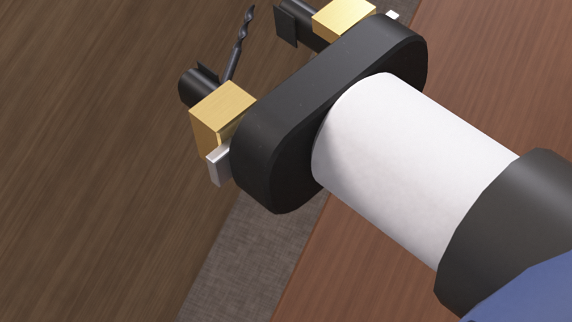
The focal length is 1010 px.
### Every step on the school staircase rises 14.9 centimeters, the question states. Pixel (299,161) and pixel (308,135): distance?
1.3 centimeters

